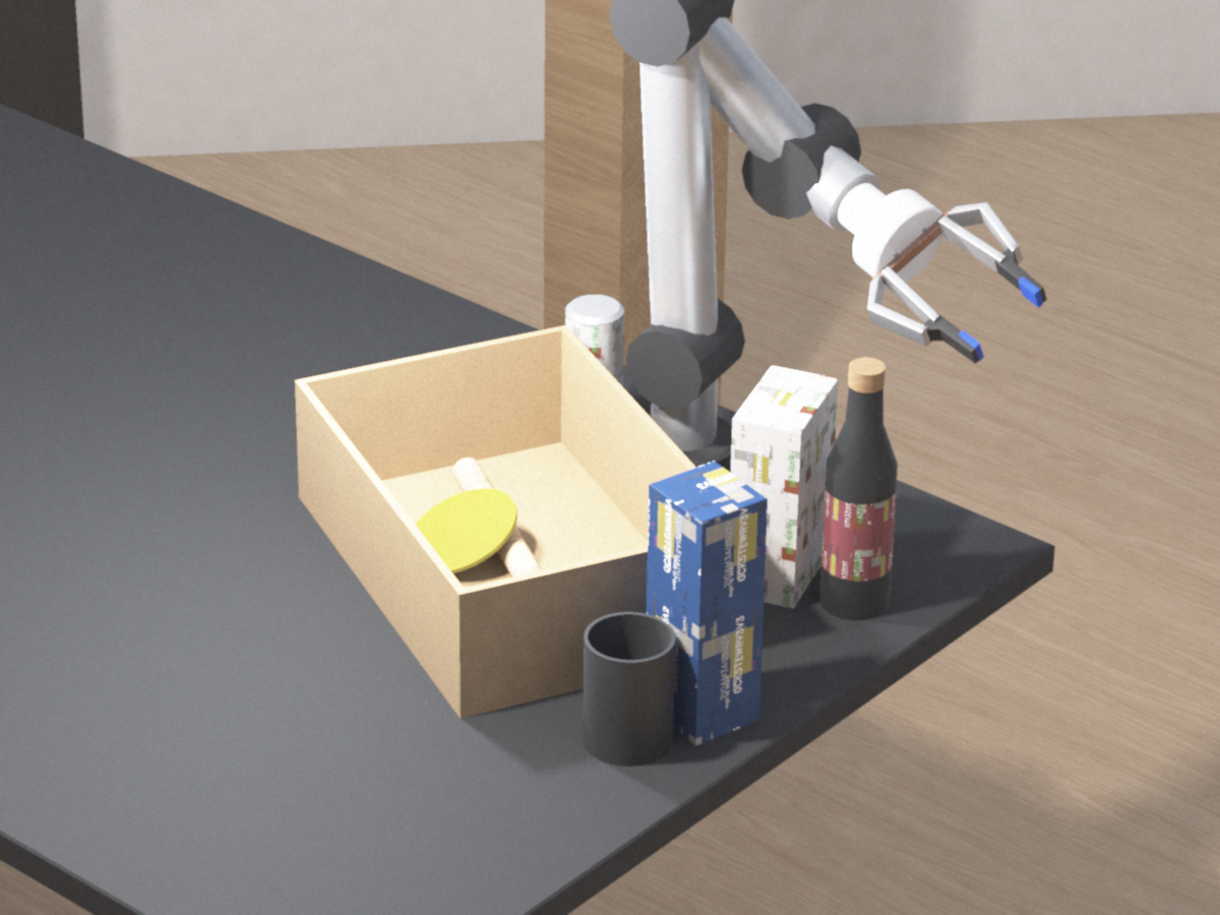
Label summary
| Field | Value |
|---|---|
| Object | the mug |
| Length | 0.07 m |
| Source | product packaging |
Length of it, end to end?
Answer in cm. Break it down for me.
Actual size: about 7.0 cm (your figure)
No estimate is needed, so the answer is 7.0 cm.
